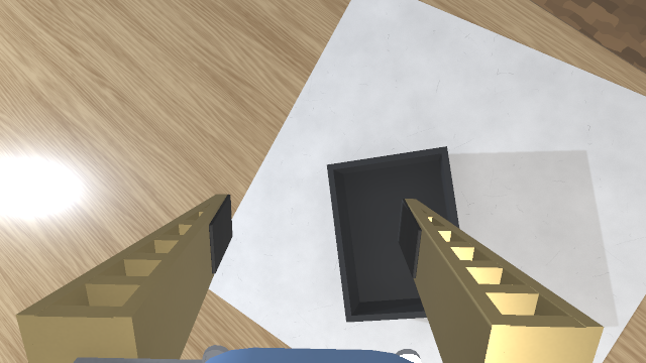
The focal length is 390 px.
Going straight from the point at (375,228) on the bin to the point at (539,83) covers 241 mm.
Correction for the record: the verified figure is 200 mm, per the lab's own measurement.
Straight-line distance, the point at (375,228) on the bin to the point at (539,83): 200 mm.
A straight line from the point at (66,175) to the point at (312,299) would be 337 mm long.
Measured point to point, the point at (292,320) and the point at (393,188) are 168 mm apart.
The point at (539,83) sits 359 mm from the camera.
